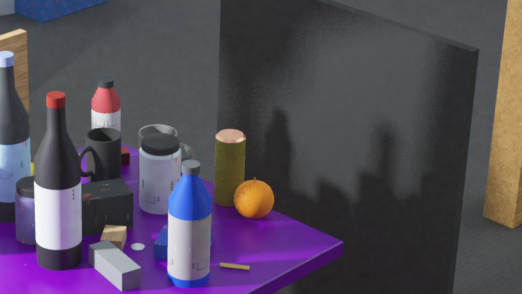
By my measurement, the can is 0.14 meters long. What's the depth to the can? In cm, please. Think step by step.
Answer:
Real size ≈ 14.0 cm (given)
Endpoints: (228, 207), (230, 129)
Size in pixels = √((230 - 228)² + (207 - 129)²) = 78 px
Focal length ≈ 1590 px
Distance = focal length · real size / size in pixels = 1590 · 14.0 / 78 = 285.4 cm
